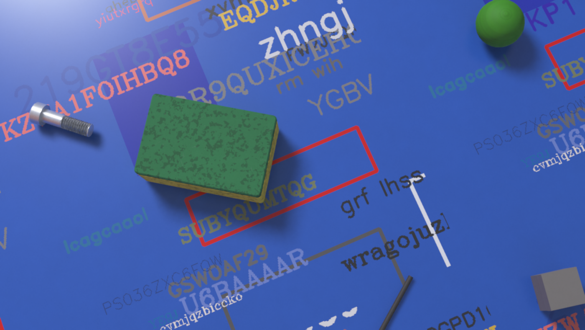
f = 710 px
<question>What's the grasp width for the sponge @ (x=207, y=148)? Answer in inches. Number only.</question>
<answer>2.8</answer>
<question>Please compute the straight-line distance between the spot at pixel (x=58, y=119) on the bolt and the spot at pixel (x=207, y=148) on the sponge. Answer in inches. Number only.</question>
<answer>5.3</answer>
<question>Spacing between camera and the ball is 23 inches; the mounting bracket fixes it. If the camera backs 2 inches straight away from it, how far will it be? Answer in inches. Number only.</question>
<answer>25</answer>
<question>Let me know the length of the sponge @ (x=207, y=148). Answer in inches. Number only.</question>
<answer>4.2</answer>
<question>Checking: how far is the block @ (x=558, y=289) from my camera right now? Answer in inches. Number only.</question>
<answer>21.7</answer>
